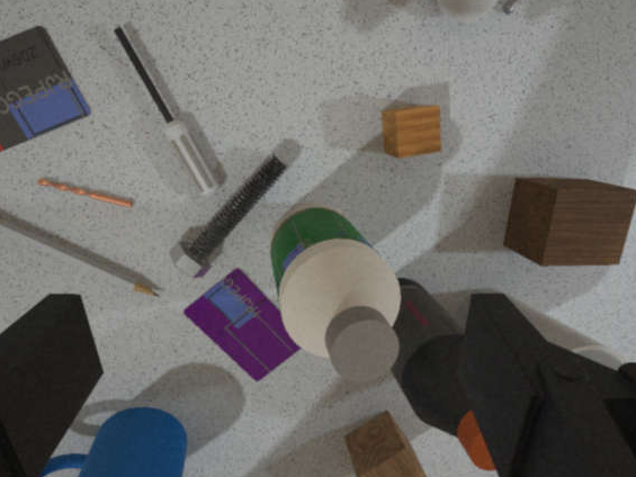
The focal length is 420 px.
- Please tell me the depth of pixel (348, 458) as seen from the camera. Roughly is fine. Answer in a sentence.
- Along the camera's viewing axis, pixel (348, 458) is 38 centimeters out.
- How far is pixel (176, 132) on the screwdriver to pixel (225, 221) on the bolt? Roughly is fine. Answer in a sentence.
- The straight-line distance between pixel (176, 132) on the screwdriver and pixel (225, 221) on the bolt is 6 centimeters.
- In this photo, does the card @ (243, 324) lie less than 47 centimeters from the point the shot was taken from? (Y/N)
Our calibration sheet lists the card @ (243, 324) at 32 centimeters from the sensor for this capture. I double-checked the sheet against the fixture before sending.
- Y
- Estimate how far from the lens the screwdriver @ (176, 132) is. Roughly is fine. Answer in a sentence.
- The range from the camera to the screwdriver @ (176, 132) is 26 centimeters.
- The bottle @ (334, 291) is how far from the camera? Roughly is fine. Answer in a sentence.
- The z-distance from the camera to the bottle @ (334, 291) is 19 centimeters.
